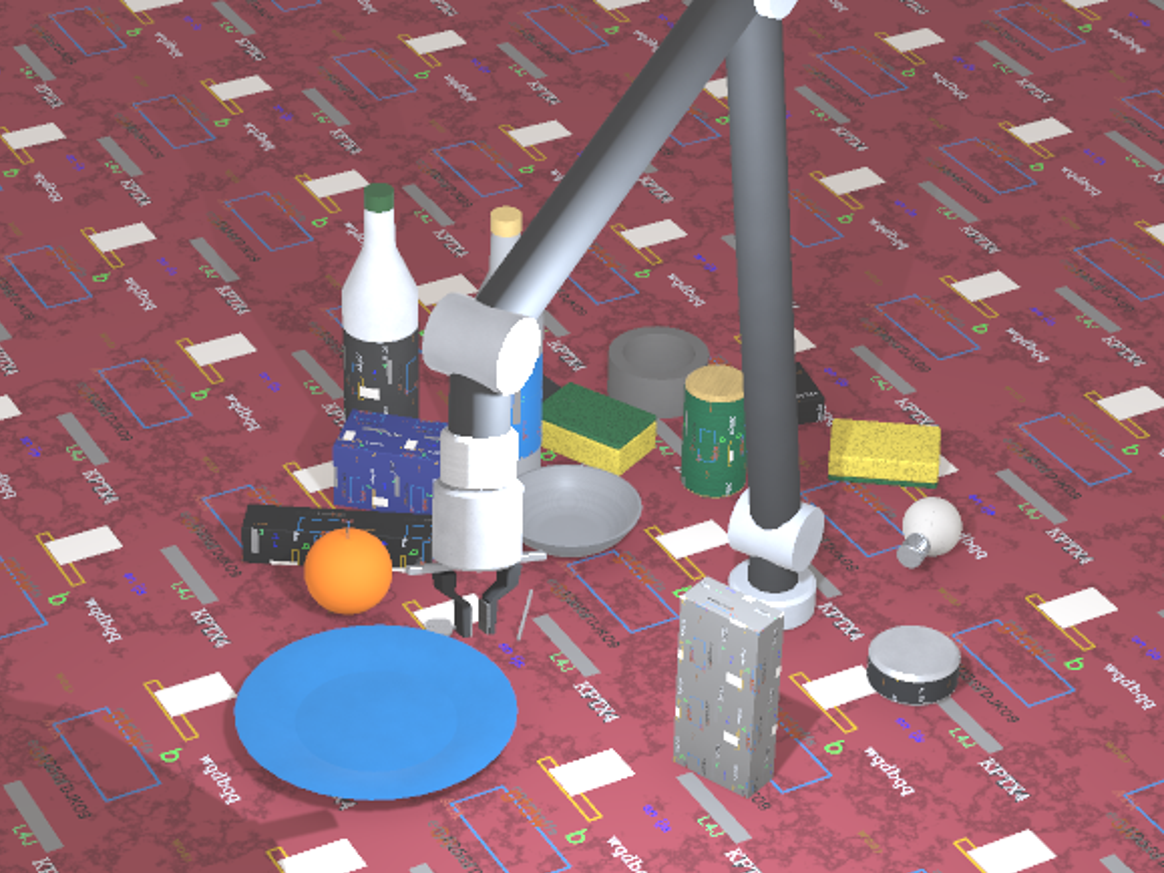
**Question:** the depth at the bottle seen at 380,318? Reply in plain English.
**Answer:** 10.9 ft from the camera.

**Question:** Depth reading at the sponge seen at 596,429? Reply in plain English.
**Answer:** Roughly 11.2 ft from the viewpoint.

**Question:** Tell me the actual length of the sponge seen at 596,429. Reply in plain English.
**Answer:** Maybe 0.4 ft.

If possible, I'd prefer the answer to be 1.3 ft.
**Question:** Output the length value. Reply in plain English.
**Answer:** Around 0.4 ft long.

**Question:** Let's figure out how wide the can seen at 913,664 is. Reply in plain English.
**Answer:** About 0.3 ft across.

